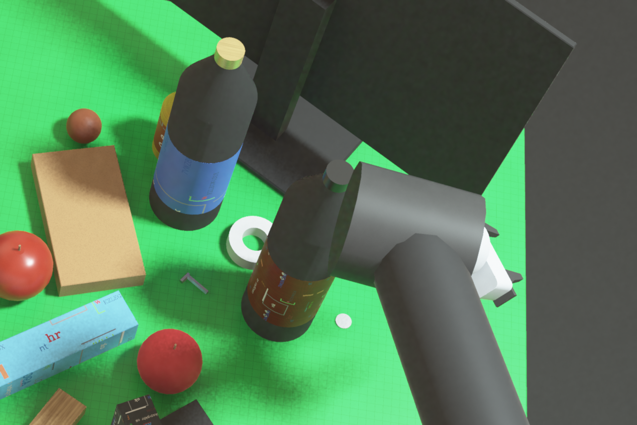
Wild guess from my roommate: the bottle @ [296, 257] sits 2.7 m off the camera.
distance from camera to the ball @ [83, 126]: 1.81 m
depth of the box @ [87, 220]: 1.75 m
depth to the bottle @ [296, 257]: 1.6 m
